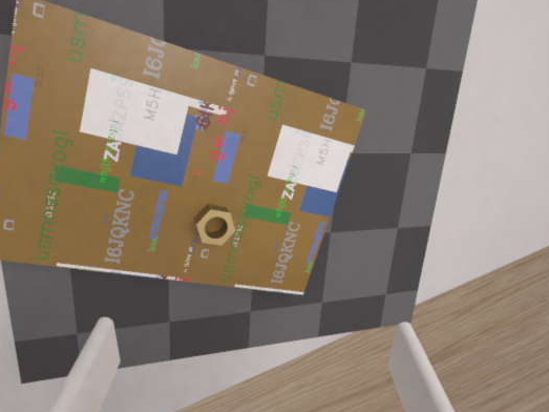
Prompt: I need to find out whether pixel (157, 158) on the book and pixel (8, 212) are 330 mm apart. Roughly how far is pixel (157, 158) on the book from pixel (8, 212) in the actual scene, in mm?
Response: 75 mm

